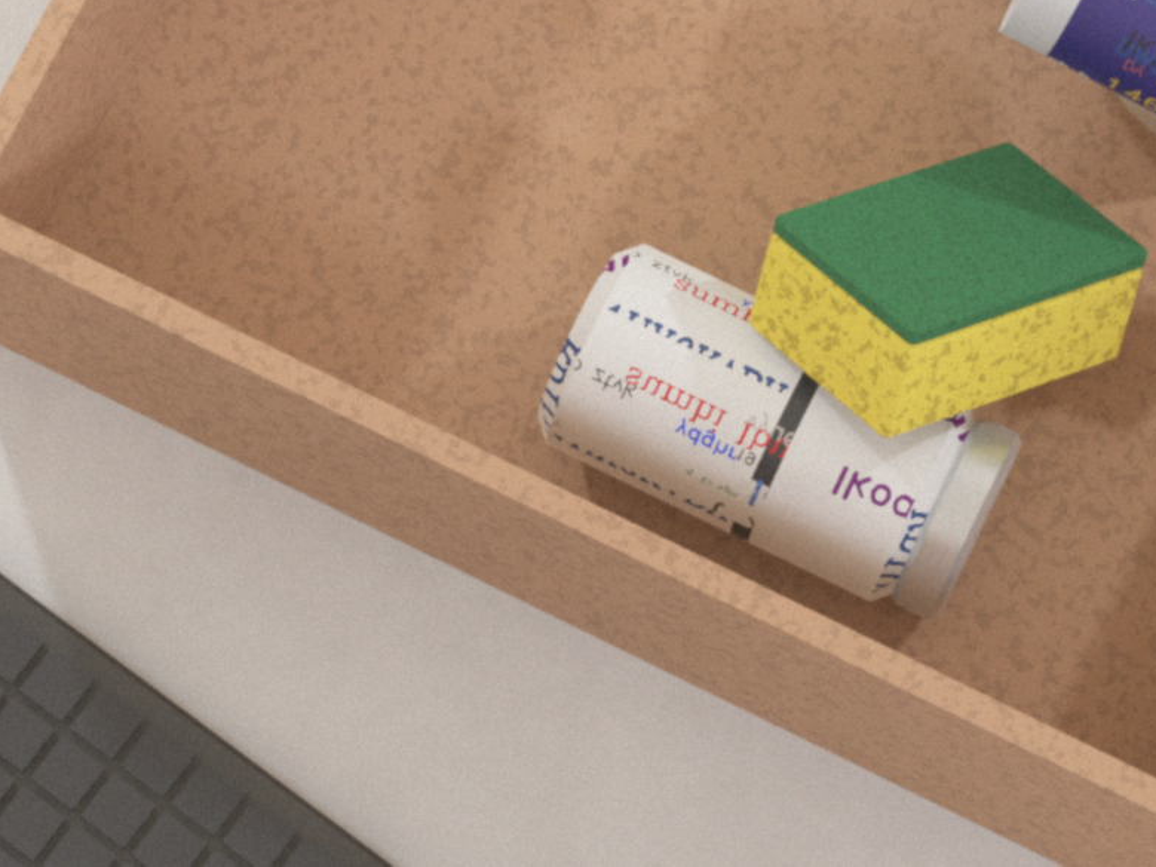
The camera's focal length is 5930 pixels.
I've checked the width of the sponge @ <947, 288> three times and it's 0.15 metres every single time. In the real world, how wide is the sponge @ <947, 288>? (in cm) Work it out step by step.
True size ≈ 15.0 cm (your figure)
Answer: 15.0 cm
